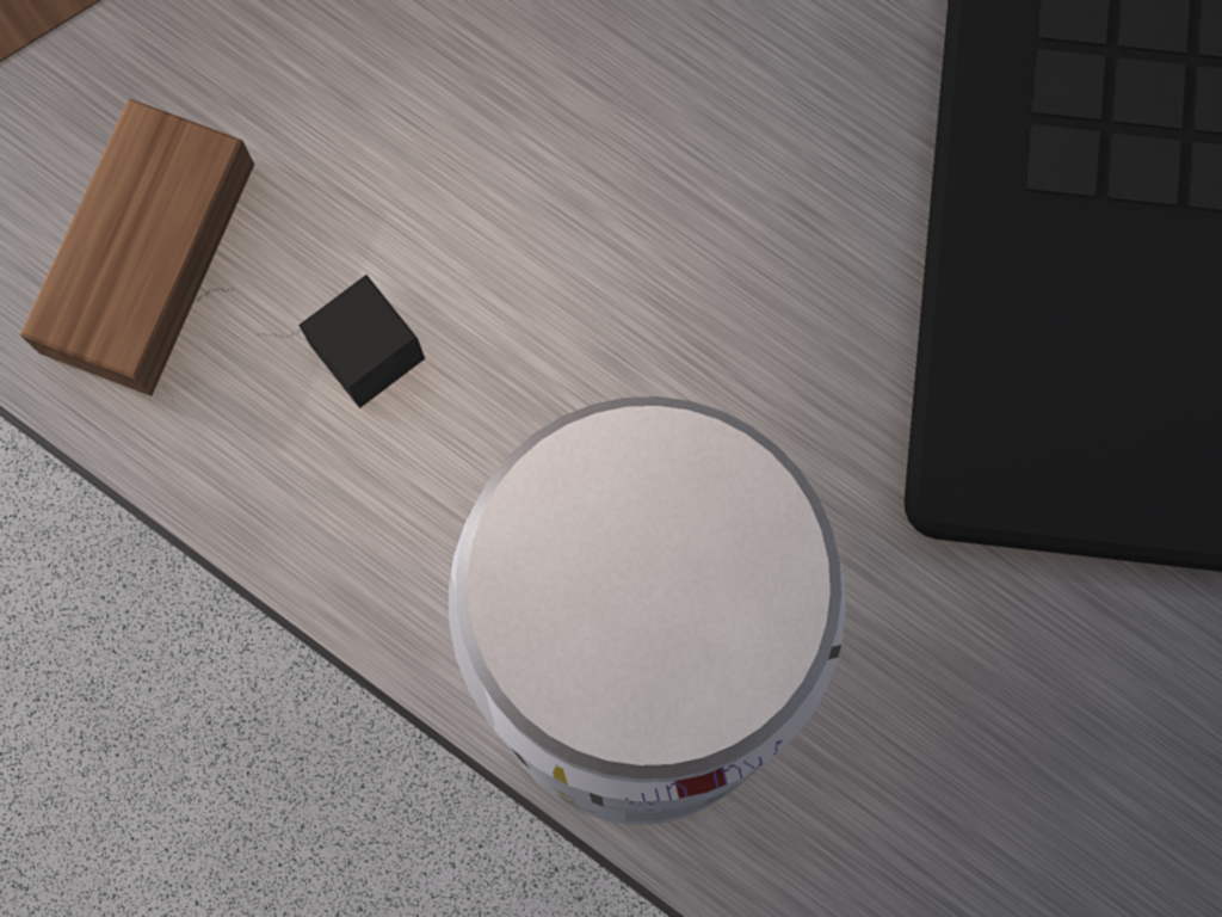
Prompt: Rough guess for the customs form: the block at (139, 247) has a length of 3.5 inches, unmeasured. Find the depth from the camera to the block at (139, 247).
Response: Around 18.4 inches.

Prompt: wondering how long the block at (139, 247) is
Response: Roughly 2.5 inches at its longest.

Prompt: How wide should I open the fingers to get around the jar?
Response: About 2.6 inches.

